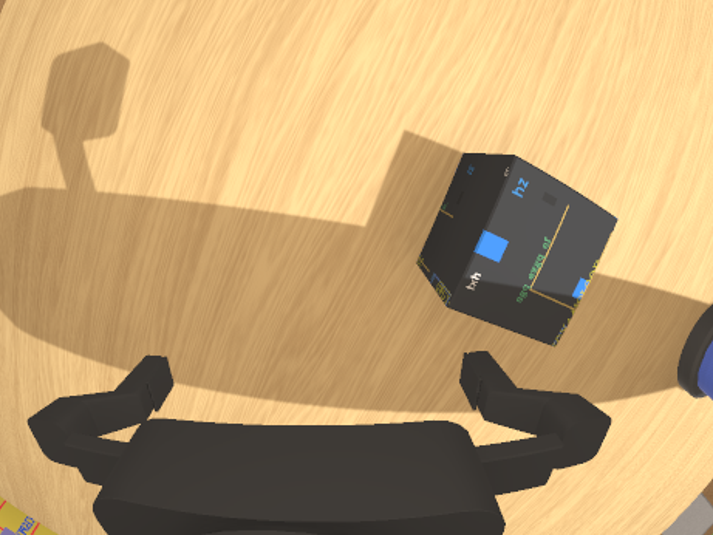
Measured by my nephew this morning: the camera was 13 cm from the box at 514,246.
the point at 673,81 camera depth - 17 cm
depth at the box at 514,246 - 13 cm
